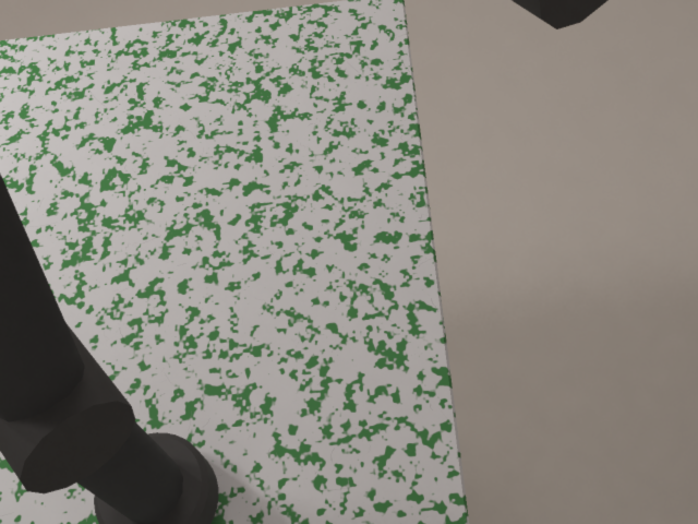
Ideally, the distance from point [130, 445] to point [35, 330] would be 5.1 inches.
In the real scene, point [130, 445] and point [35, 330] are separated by 5.6 inches, point to point.
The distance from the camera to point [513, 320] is 61.9 inches.
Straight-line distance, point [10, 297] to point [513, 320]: 52.9 inches.
